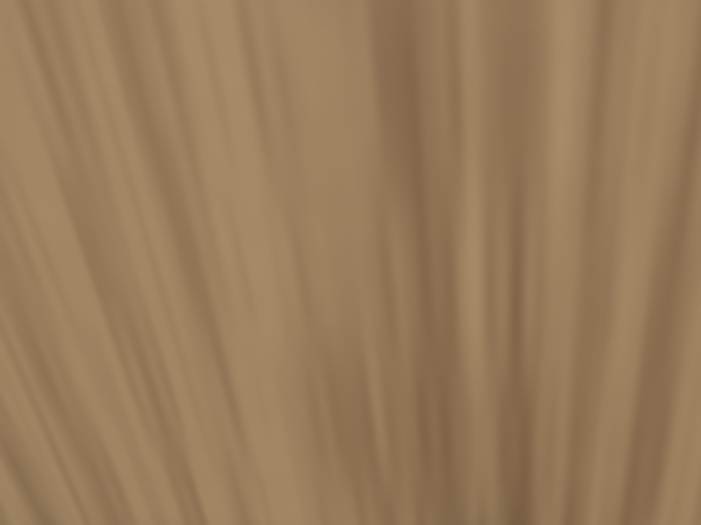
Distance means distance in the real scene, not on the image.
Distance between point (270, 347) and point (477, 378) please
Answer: 32 mm.
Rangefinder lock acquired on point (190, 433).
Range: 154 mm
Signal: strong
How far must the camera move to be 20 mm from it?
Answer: 134 mm.
